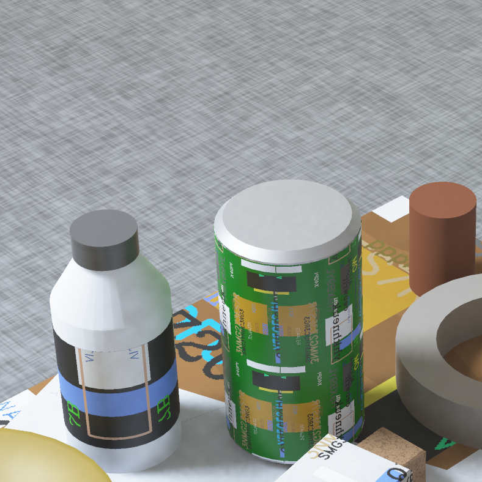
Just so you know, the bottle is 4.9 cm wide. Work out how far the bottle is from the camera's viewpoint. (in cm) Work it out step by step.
Real span ≈ 4.9 cm (given)
Edge pixels: (55, 346), (173, 336)
Apparent span = √((173 - 55)² + (346 - 336)²) = 118 px
Focal length ≈ 2050 px
Distance = focal length × real span / apparent span = 2050 × 4.9 / 118 = 85.1 cm
